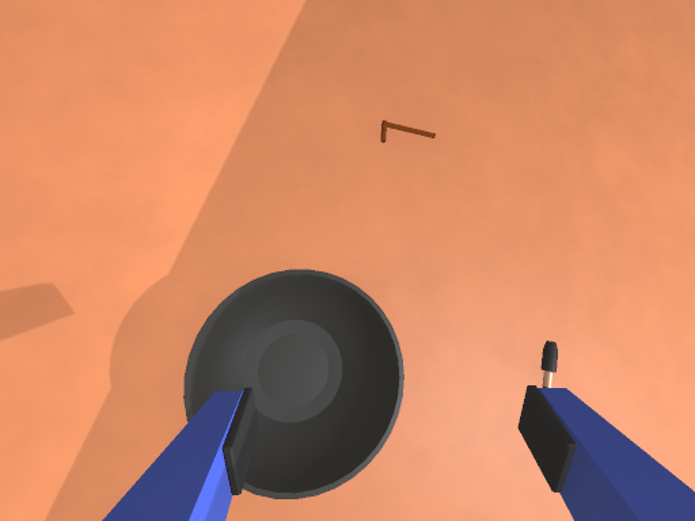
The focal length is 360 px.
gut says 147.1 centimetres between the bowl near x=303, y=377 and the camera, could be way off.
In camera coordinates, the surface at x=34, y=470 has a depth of 19.4 centimetres.
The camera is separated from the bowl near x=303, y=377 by 23.5 centimetres.
